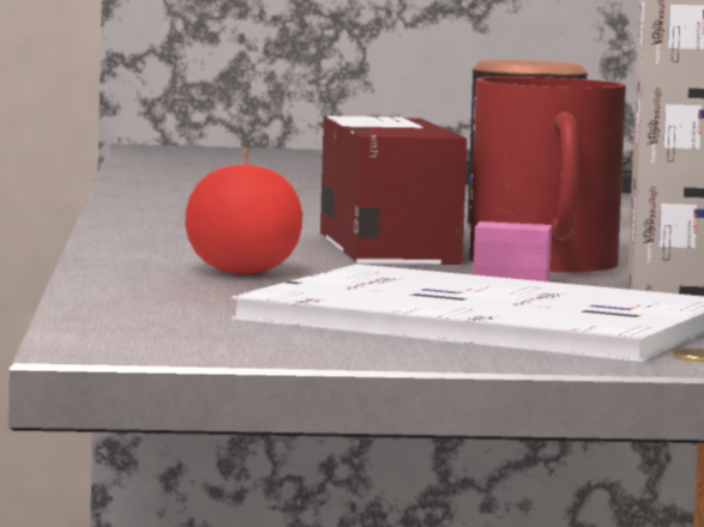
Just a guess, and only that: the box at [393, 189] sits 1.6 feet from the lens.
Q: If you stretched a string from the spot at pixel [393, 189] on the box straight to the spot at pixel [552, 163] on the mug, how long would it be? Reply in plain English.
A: Roughly 0.3 feet in a straight line.
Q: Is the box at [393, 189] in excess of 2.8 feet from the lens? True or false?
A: true
